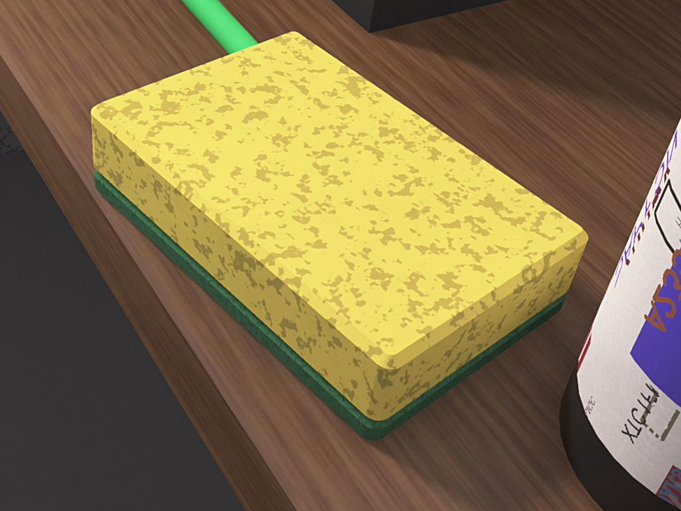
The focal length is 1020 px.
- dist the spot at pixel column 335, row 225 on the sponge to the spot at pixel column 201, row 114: 5 cm
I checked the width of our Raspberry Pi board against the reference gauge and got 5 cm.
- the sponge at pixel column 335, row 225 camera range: 23 cm
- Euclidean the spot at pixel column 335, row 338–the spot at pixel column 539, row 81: 16 cm
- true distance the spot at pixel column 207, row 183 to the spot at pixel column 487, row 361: 8 cm
